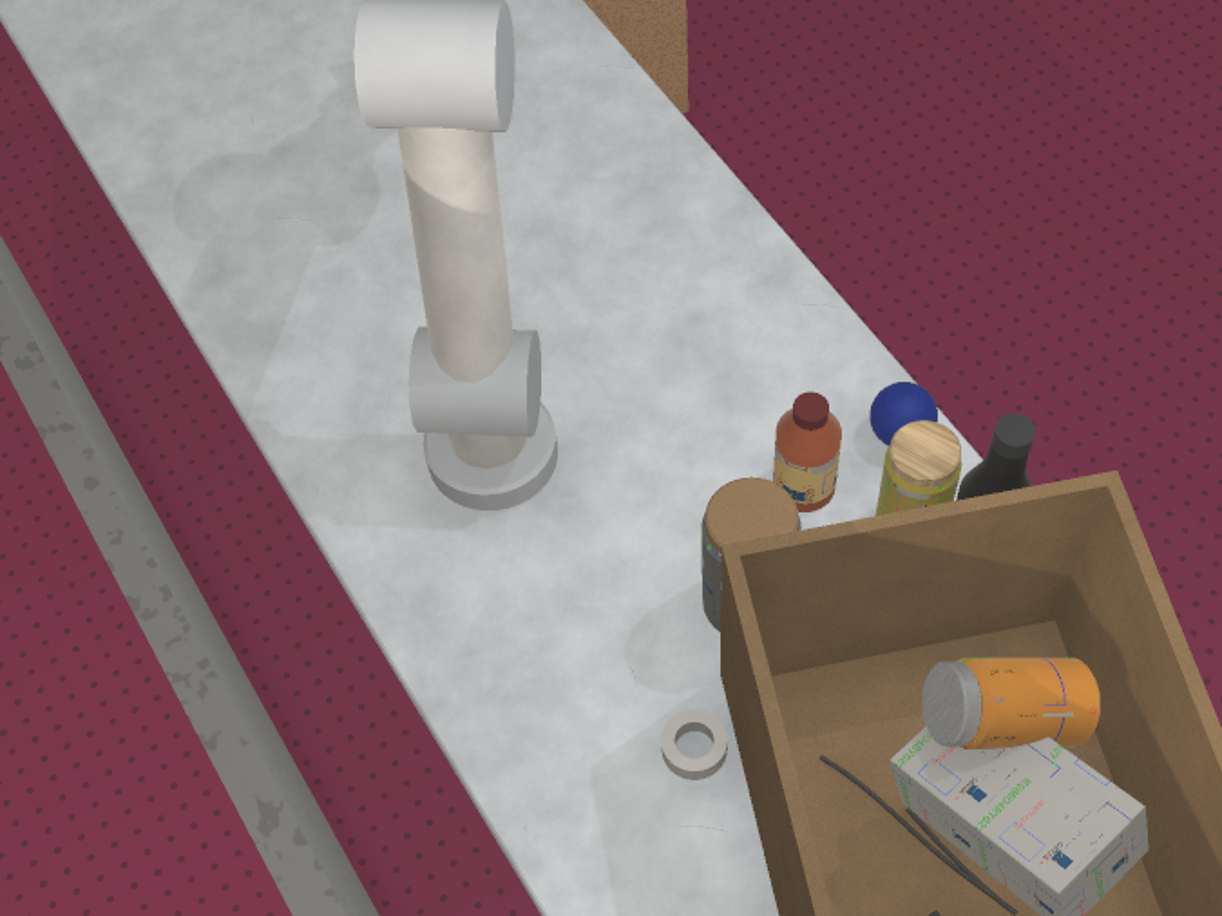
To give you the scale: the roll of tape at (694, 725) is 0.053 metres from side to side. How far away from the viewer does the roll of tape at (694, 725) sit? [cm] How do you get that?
True size ≈ 5.3 cm (your figure)
Opposite edges: (661, 744), (726, 744)
Apparent size = 726 - 661 = 65 px
Focal length ≈ 1640 px
Distance = focal length · true size / apparent size = 1640 · 5.3 / 65 = 133.7 cm
